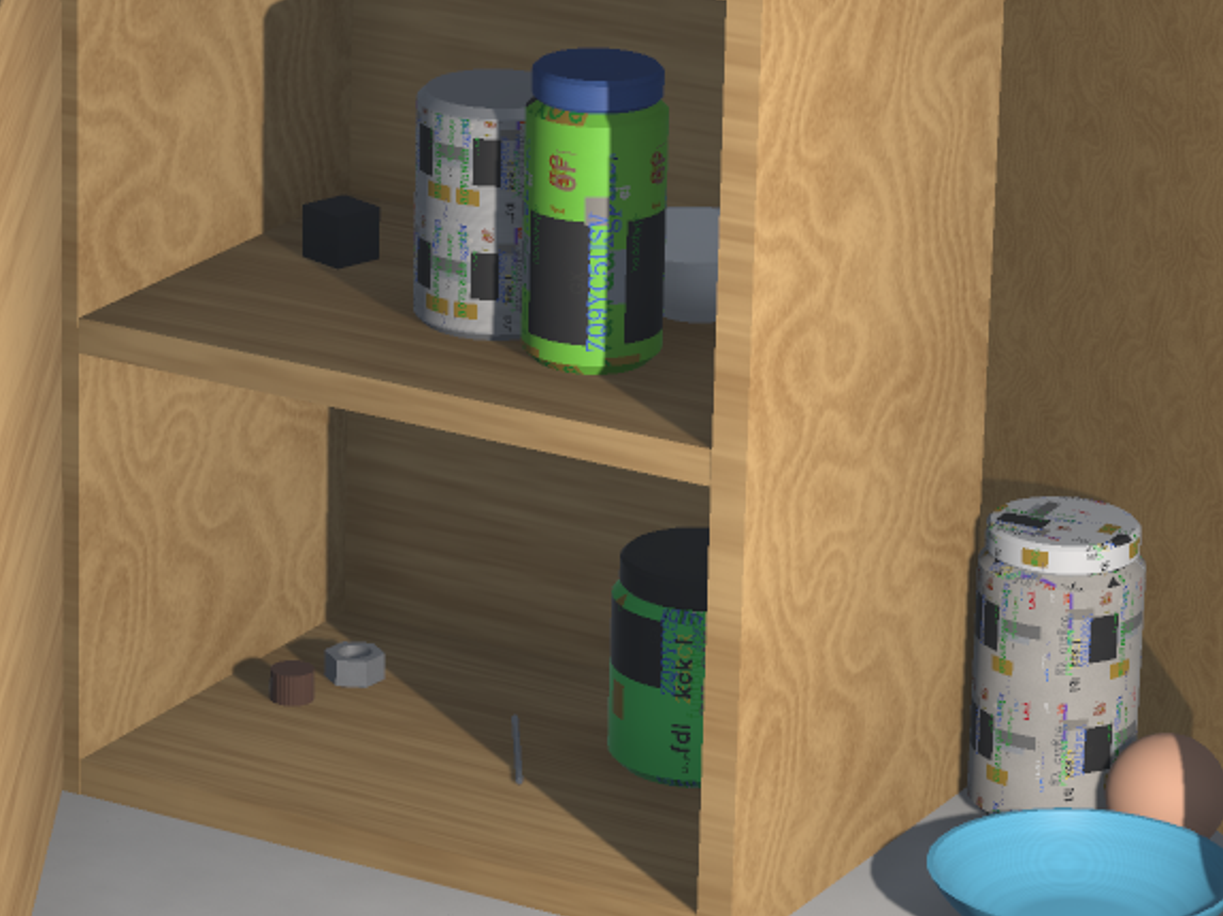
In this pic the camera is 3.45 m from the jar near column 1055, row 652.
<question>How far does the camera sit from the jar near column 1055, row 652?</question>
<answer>3.45 m</answer>
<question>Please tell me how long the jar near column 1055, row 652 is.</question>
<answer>0.18 m</answer>
